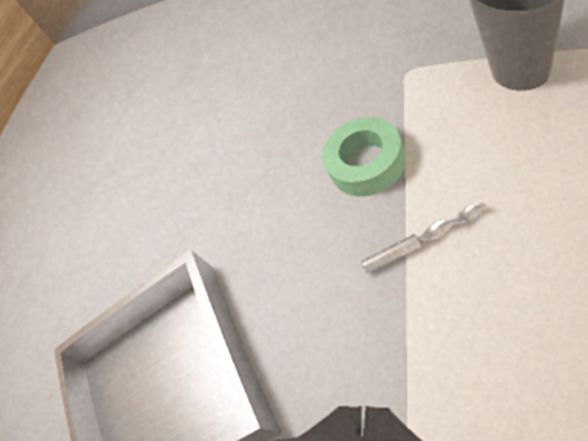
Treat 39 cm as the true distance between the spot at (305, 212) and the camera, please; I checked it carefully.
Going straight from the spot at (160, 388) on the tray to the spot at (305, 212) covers 18.5 cm.
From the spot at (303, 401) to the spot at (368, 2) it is 42.5 cm.
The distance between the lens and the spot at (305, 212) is 39 cm.
